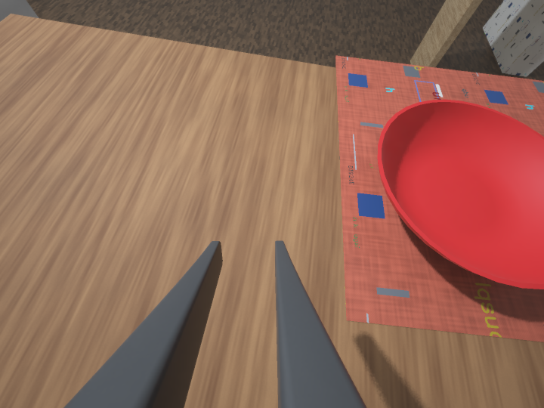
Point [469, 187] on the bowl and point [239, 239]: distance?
0.201 m
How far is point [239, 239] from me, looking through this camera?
0.175 m
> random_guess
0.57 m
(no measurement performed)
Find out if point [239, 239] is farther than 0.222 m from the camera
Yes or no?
no
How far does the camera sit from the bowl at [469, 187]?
0.203 m
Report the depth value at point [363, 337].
0.151 m
